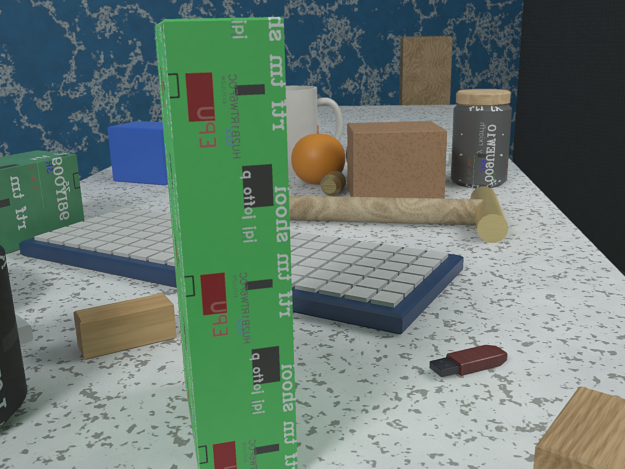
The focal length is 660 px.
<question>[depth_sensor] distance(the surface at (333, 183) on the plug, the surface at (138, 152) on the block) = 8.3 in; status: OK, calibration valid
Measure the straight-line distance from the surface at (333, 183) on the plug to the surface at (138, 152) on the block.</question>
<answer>8.3 in</answer>
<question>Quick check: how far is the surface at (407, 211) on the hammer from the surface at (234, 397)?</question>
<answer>approximately 12.5 in</answer>
